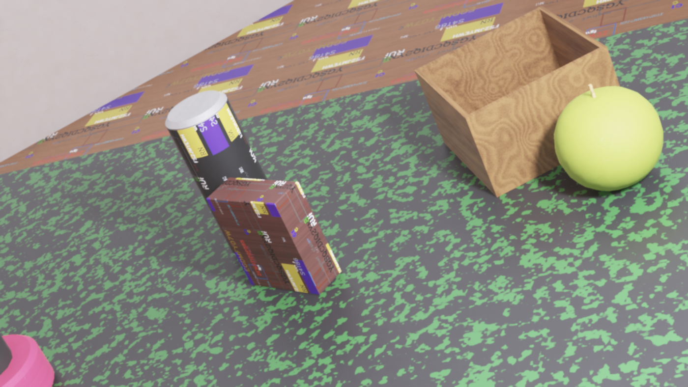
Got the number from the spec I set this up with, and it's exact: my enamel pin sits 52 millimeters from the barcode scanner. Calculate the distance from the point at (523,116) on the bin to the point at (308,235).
184 millimeters
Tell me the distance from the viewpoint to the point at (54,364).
1042 millimeters
